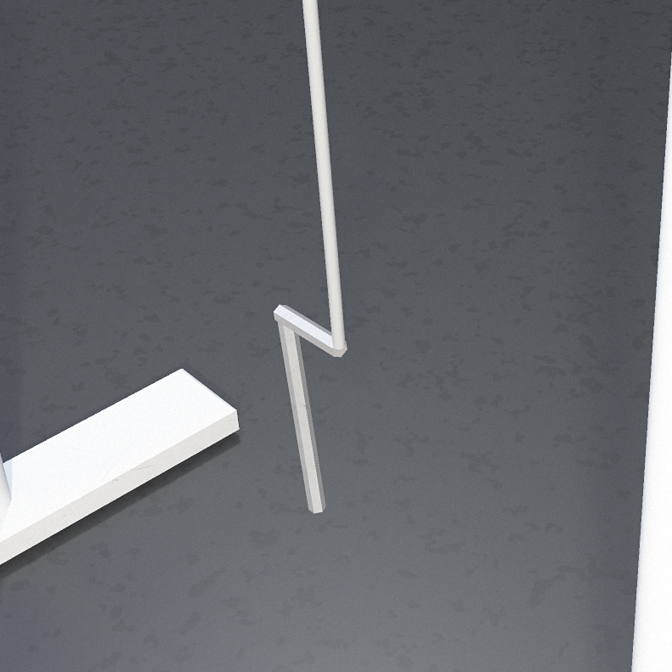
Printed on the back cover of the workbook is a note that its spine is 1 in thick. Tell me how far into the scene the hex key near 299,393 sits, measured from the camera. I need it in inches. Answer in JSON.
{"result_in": 11.2}
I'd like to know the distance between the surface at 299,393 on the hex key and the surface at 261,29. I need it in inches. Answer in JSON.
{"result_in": 19.2}
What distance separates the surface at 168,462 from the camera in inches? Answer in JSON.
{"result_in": 19.5}
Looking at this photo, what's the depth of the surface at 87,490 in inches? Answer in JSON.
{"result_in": 18.9}
